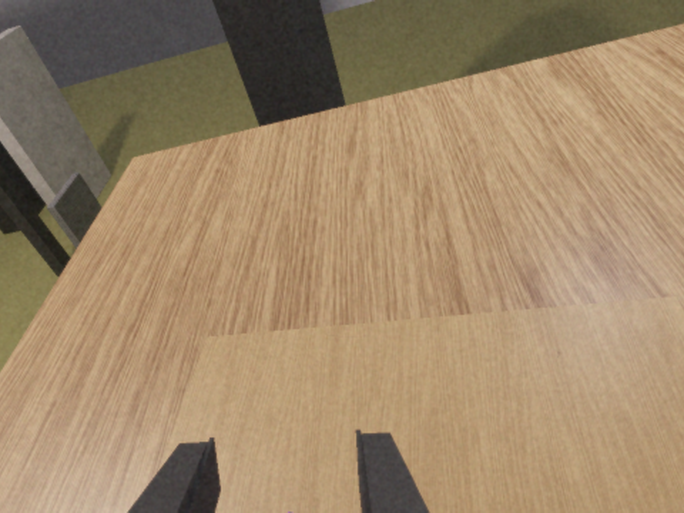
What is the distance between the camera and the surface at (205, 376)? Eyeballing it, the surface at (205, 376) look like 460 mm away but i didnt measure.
397 mm
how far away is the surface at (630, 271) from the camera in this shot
378 mm
